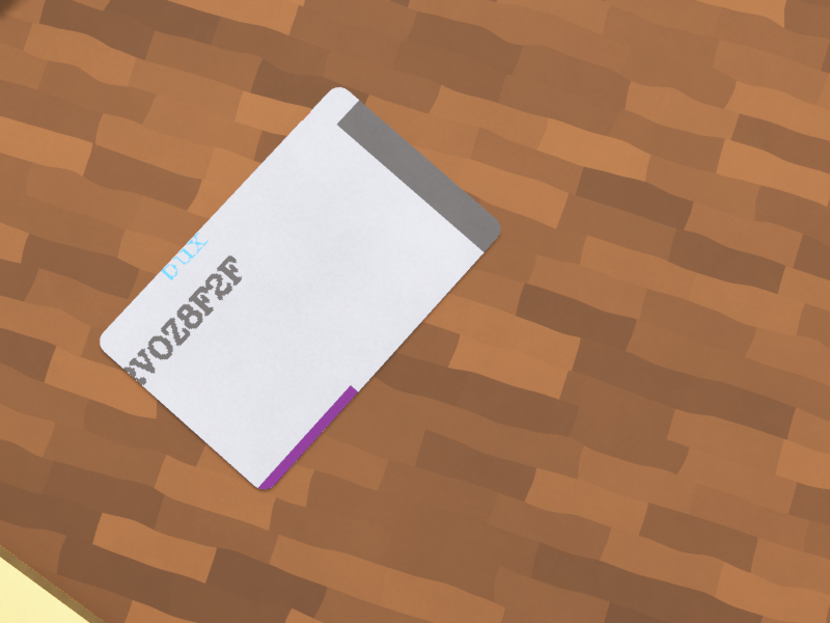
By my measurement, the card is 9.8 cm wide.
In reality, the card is 9.8 cm wide.
